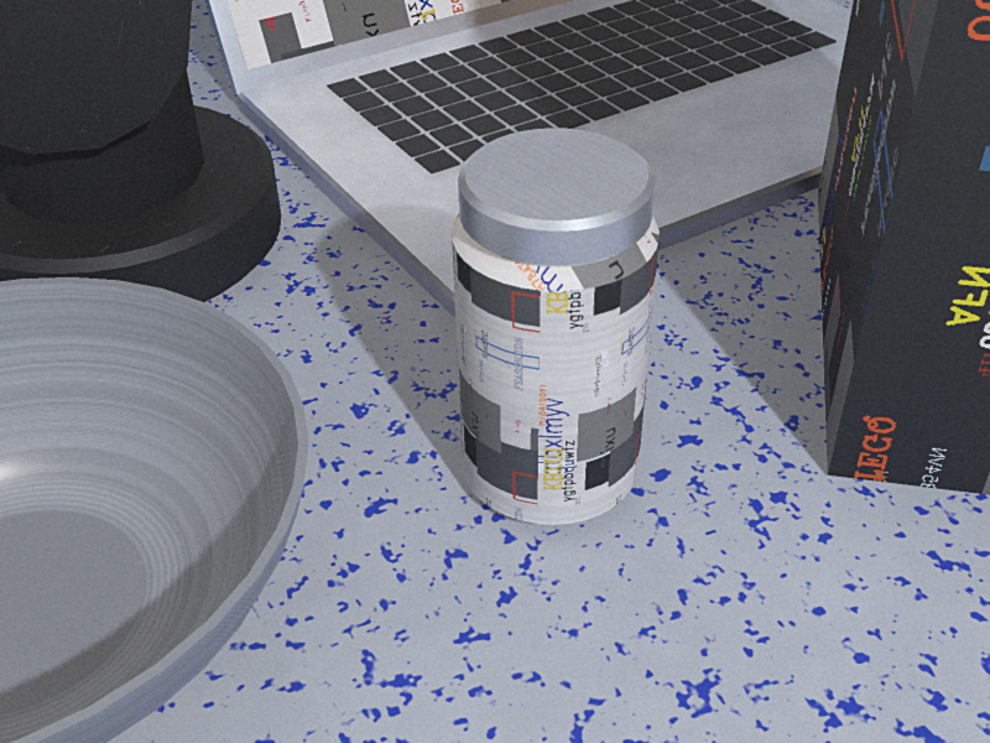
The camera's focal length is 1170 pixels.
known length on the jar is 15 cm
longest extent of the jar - 15 cm
